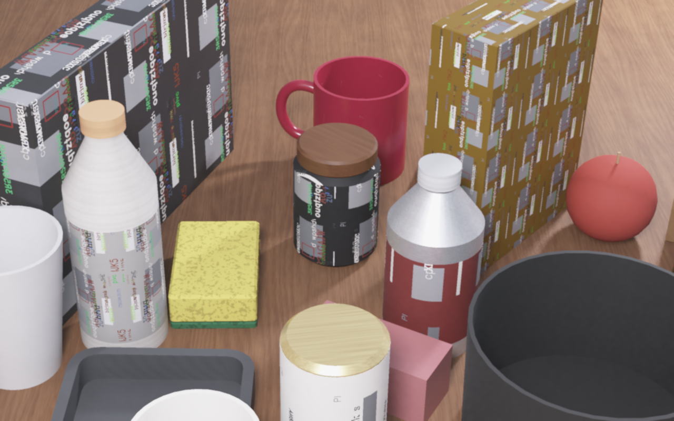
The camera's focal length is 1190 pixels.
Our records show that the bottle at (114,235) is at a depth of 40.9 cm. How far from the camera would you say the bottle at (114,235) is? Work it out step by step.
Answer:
Depth = 40.9 cm (given)
Answer: 40.9 cm
